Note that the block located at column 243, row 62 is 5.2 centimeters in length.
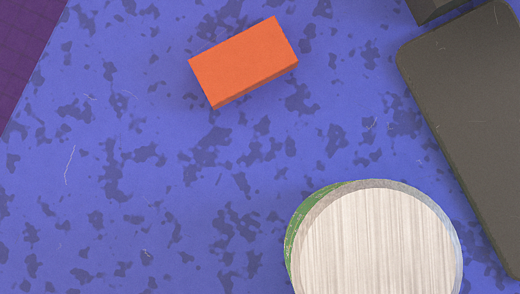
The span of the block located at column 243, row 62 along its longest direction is 5.2 centimeters.
